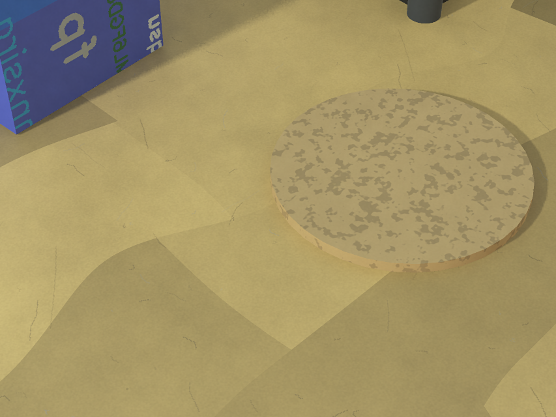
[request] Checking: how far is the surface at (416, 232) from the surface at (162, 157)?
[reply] 0.095 metres
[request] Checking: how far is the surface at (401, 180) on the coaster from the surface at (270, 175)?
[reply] 0.045 metres
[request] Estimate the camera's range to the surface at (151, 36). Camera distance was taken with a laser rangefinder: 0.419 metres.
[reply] 0.419 metres
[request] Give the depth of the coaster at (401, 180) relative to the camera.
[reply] 0.365 metres
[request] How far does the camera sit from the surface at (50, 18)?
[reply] 0.373 metres
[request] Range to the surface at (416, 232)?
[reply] 0.347 metres
